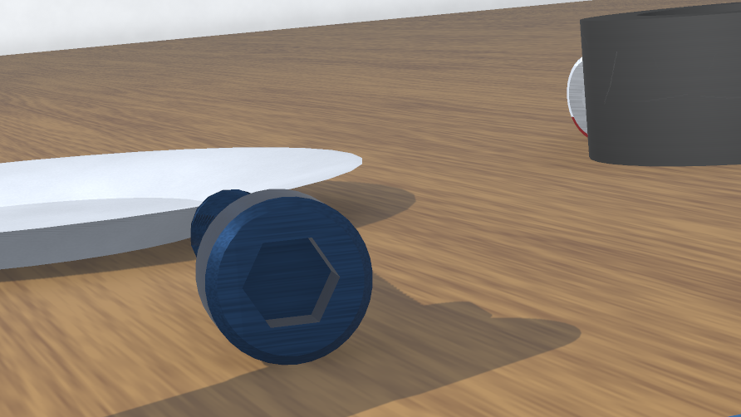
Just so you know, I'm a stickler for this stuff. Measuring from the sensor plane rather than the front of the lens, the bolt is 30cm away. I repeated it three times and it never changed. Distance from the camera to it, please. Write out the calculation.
Distance from the camera = 30.0 cm, as given
There's nothing to calculate: the depth is 30.0 cm.
